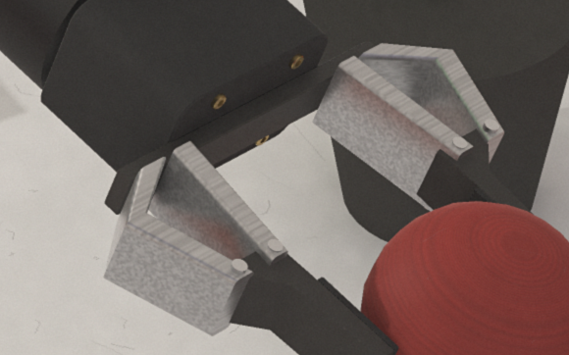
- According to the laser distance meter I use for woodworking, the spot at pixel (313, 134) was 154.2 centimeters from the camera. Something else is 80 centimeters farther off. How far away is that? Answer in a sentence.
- That comes to 234.2 centimeters.
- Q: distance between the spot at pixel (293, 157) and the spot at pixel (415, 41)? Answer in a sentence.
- From the spot at pixel (293, 157) to the spot at pixel (415, 41) it is 10.5 centimeters.
